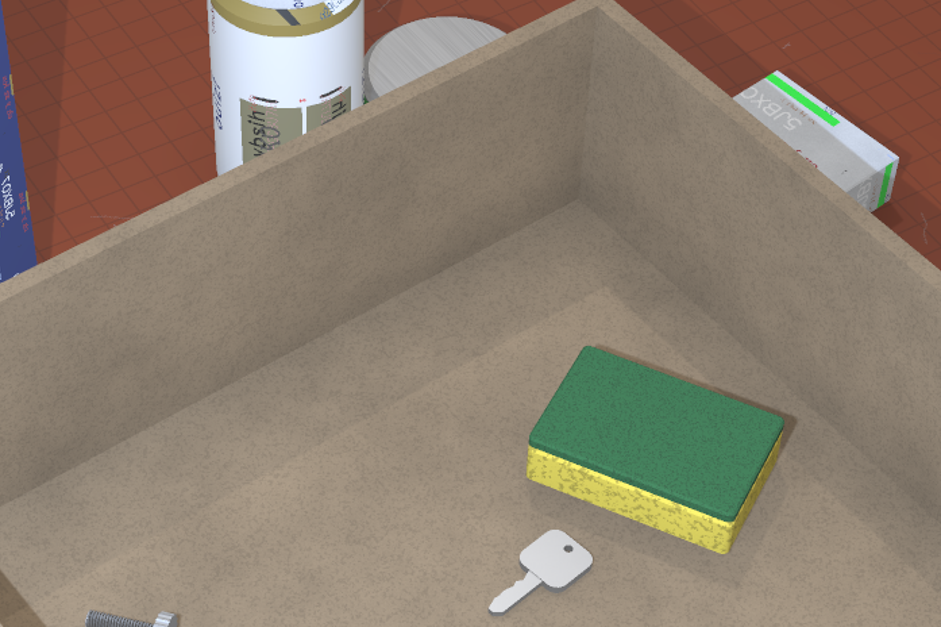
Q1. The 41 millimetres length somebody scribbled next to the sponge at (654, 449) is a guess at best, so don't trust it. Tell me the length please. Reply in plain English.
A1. around 98 millimetres

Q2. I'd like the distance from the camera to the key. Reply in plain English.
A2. 1046 millimetres from the camera.

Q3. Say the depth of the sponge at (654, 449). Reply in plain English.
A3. It's 1057 millimetres away.

